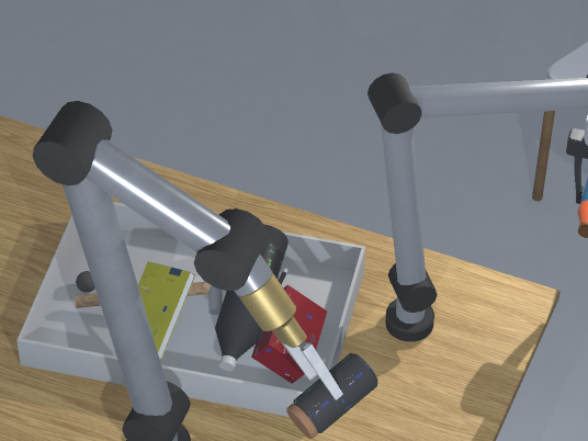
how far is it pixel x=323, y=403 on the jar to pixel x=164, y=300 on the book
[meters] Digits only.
0.58
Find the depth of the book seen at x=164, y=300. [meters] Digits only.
3.68
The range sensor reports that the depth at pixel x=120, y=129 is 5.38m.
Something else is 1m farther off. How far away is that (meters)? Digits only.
6.38
